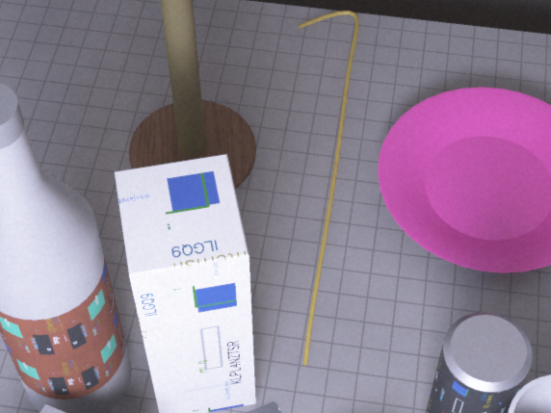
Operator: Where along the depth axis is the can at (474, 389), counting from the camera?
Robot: 658 millimeters
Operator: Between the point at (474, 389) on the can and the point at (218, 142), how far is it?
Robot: 343 millimeters
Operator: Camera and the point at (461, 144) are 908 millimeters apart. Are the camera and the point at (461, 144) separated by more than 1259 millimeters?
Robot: no
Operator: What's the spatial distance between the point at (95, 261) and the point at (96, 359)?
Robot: 93 millimeters
